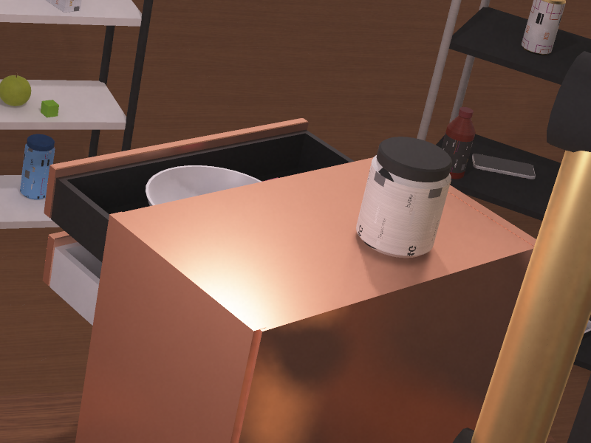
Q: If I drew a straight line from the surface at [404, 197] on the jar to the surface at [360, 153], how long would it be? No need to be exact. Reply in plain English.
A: The straight-line distance between the surface at [404, 197] on the jar and the surface at [360, 153] is 2.5 m.
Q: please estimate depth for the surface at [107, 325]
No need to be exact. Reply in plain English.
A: The distance from the camera to the surface at [107, 325] is 1.5 m.
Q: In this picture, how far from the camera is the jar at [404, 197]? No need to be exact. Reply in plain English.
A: Relative to the camera, the jar at [404, 197] sits at a depth of 1.5 m.
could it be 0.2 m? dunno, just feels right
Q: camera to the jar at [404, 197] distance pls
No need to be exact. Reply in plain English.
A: The depth of the jar at [404, 197] is 1.5 m.
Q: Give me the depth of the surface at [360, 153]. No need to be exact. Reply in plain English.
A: The scene depth at the surface at [360, 153] is 4 m.
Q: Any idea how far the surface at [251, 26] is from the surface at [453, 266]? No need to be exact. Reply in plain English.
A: The 3D distance between the surface at [251, 26] and the surface at [453, 266] comes to 3.3 m.
